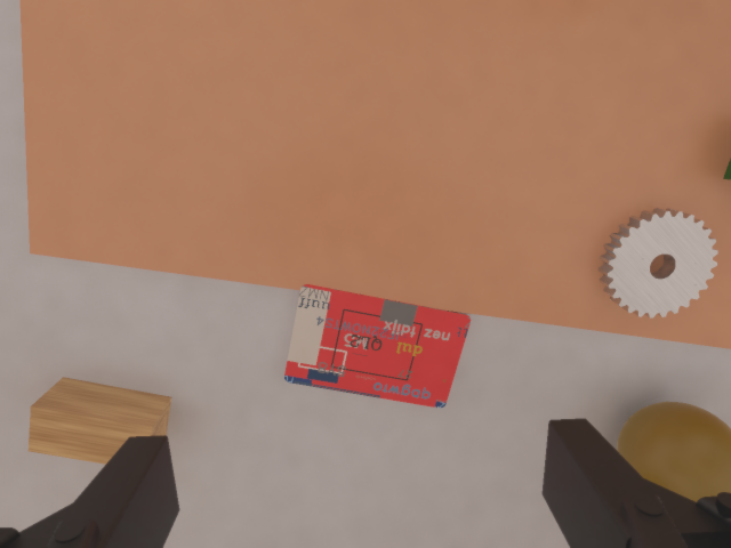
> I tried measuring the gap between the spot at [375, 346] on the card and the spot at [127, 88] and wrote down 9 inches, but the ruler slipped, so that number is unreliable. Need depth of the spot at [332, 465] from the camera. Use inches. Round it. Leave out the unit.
11
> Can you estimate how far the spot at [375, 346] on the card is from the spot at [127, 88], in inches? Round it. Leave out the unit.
6
